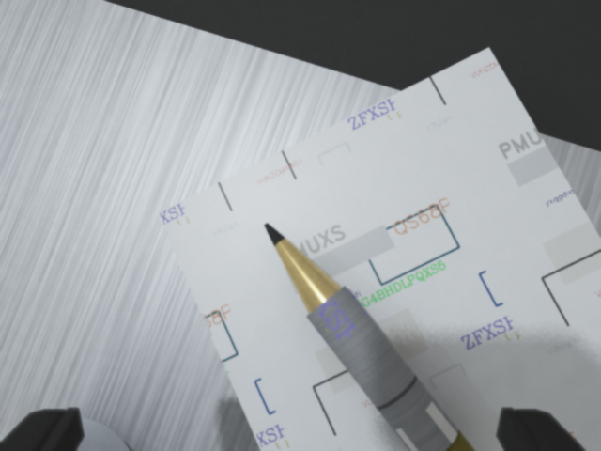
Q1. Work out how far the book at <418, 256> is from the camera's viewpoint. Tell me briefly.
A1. The book at <418, 256> is at a depth of 145mm.

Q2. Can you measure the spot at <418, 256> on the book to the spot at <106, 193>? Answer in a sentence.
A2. The direct distance between the spot at <418, 256> on the book and the spot at <106, 193> works out to 115mm.

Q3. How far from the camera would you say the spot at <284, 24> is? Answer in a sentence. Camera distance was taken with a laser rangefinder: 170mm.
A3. The range from the camera to the spot at <284, 24> is 170mm.

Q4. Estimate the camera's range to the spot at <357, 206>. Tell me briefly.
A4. Measured from the camera, the spot at <357, 206> is 145mm away.

